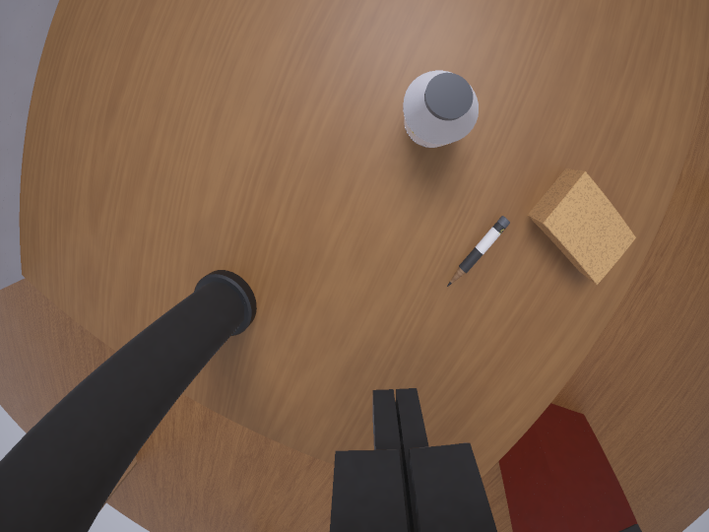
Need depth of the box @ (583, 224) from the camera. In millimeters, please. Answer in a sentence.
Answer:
The depth is 296 millimetres.
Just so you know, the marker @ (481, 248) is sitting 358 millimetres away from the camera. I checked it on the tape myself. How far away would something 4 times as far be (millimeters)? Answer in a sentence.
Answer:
That comes to 1432 millimetres.
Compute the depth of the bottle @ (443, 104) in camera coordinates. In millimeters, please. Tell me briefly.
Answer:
Depth: 189 millimetres.
